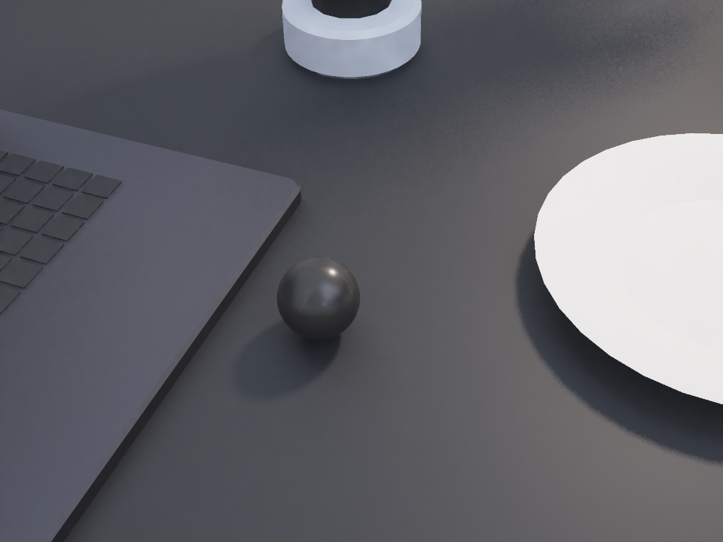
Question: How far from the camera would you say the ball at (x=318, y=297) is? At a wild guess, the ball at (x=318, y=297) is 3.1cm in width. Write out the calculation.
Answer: Real span ≈ 3.8 cm
Edges: (289, 327), (347, 269)
Apparent span = sqrt((347 - 289)^2 + (327 - 269)^2) = 82 px
Focal length ≈ 1060 px
Distance from the camera = focal length * real span / apparent span = 1060 * 3.8 / 82 = 49.1 cm
